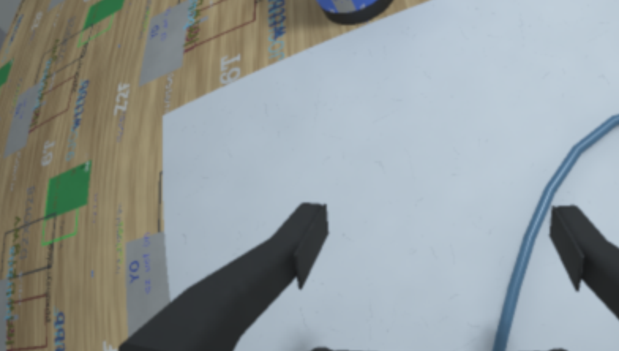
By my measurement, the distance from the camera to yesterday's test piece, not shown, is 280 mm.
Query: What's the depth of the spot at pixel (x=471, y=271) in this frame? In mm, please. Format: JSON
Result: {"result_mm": 244}
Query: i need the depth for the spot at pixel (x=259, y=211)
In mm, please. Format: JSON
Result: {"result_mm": 318}
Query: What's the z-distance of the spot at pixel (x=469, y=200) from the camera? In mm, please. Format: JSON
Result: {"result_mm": 259}
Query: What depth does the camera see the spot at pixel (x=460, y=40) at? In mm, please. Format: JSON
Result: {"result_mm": 303}
